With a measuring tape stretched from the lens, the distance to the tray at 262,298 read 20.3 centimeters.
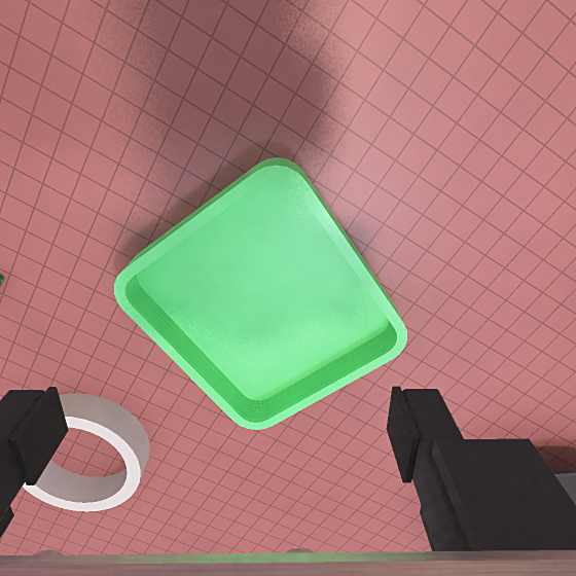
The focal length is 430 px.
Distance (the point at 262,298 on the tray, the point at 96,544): 21.5 centimeters
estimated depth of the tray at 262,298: 20.3 centimeters
